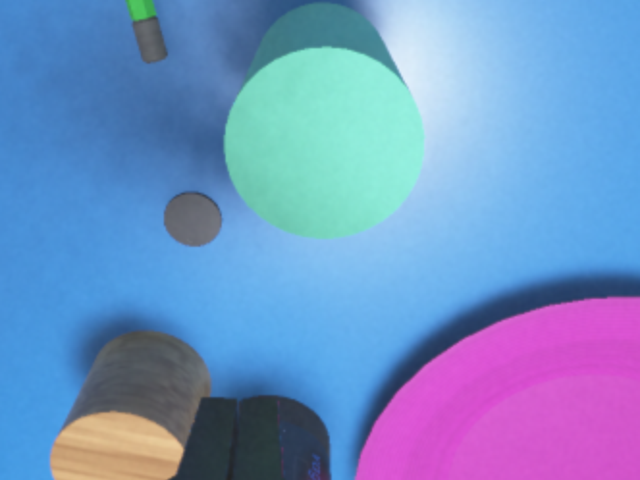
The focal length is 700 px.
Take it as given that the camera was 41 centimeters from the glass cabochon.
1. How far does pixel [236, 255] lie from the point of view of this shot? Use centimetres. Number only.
25.8
